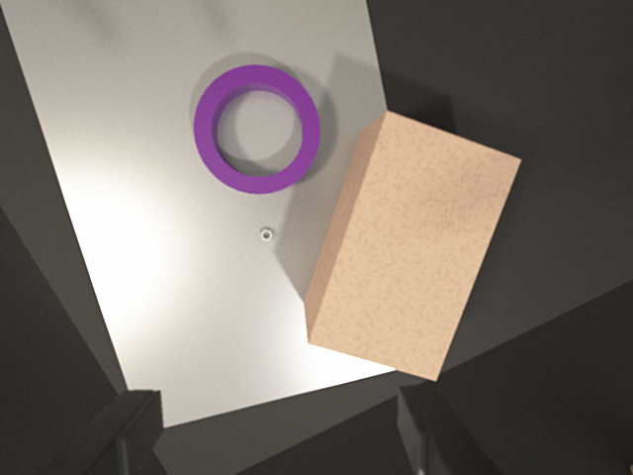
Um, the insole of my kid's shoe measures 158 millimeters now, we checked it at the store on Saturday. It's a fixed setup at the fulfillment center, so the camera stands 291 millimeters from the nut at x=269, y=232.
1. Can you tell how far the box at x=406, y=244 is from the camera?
222 millimeters
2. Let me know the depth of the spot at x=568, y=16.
288 millimeters
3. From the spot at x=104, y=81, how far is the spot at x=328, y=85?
164 millimeters
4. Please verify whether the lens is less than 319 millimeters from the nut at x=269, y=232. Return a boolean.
true
